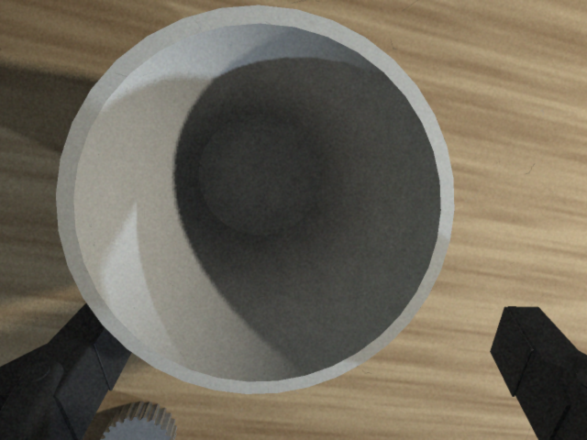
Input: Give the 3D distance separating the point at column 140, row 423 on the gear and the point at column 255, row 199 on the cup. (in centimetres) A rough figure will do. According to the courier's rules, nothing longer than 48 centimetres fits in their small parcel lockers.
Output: 11
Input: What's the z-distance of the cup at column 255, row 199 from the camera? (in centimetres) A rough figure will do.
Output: 16
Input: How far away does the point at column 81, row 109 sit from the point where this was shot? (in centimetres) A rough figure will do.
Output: 7
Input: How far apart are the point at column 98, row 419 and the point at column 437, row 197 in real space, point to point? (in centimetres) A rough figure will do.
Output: 18
